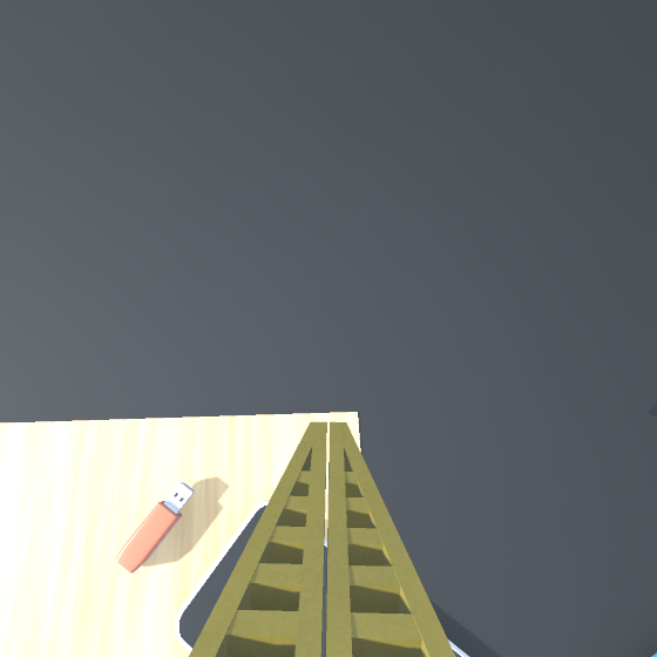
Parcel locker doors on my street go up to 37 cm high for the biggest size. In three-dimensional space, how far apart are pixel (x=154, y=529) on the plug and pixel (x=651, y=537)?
About 27 cm.
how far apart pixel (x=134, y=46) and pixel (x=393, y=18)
About 22 cm.
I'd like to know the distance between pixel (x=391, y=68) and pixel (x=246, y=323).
About 26 cm.
